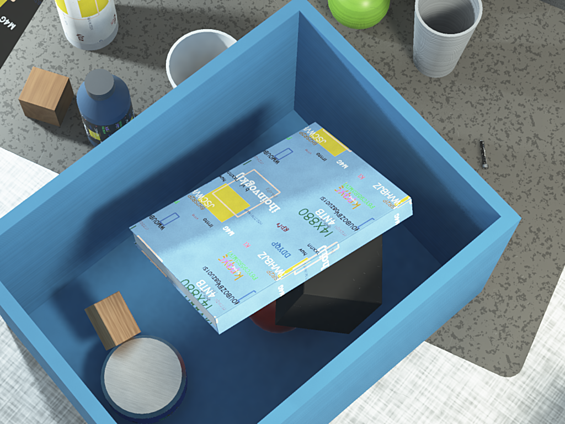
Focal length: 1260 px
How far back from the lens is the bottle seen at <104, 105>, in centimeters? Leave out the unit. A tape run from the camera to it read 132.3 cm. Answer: 132.3
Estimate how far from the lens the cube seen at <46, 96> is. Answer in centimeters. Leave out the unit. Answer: 138.6
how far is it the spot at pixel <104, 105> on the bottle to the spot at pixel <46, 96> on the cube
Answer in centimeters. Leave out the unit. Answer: 9.7
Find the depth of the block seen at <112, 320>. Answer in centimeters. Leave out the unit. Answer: 127.1
